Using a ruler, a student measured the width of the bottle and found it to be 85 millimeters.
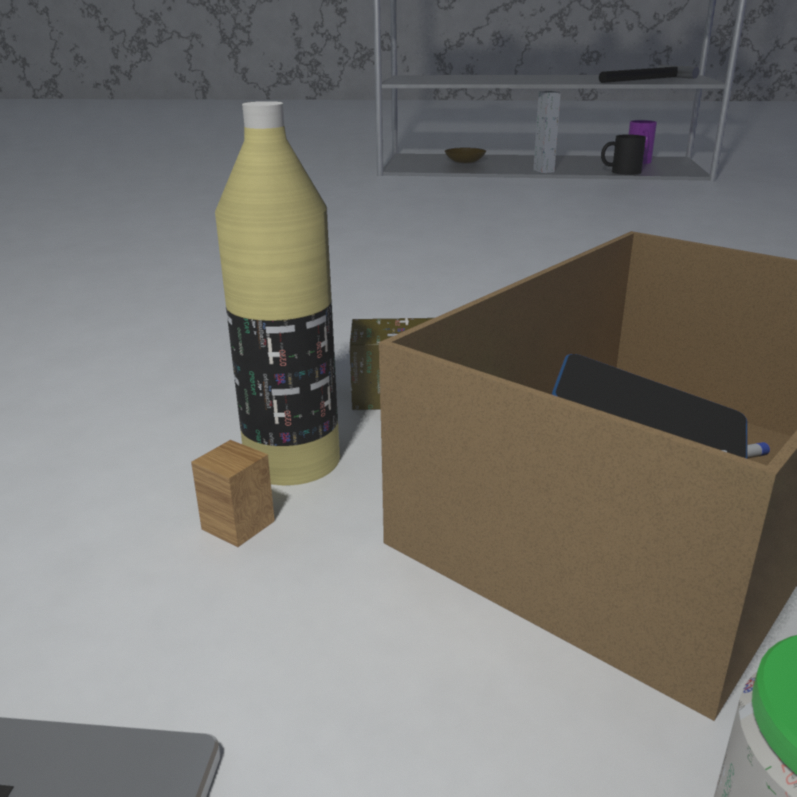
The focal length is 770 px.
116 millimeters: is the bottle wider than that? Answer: No
